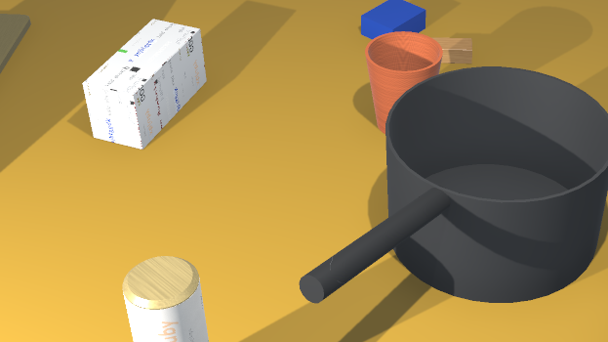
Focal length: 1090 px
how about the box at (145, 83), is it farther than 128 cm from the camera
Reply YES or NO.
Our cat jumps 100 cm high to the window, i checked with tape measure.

NO

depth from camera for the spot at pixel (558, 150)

Looks like 103 cm.

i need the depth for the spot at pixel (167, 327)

Around 77 cm.

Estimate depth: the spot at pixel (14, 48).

About 128 cm from the camera.

